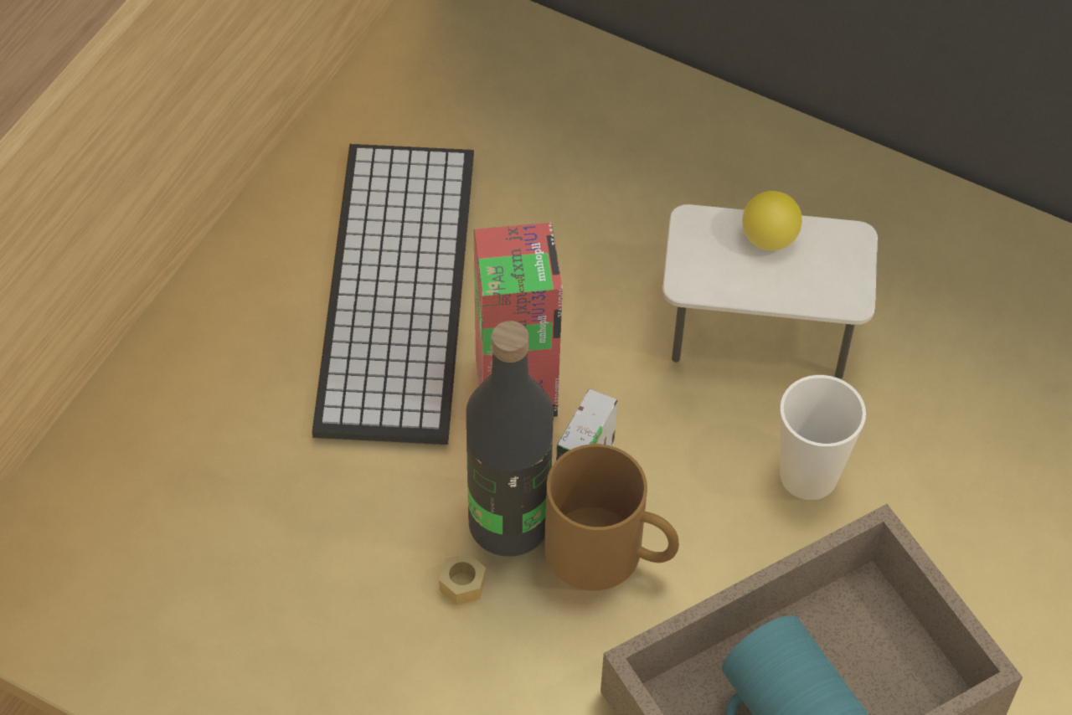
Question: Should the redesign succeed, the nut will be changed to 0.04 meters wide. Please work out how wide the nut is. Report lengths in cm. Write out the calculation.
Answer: Distance ≈ 201.0 cm
Edge pixels: (440, 573), (483, 585)
Size in the image = √((483 - 440)² + (585 - 573)²) = 45 px
Focal length ≈ 2210 px
Actual size = distance · size in the image / focal length = 201.0 · 45 / 2210 = 4.1 cm
